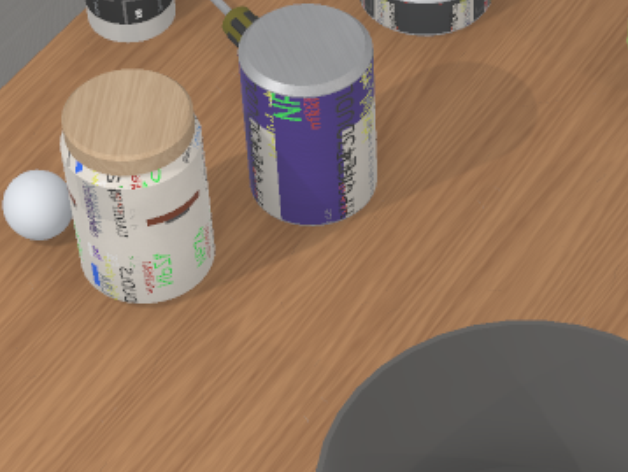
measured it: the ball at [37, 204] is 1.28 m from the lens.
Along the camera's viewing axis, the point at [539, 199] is 1.31 m out.
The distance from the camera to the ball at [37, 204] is 1.28 m.
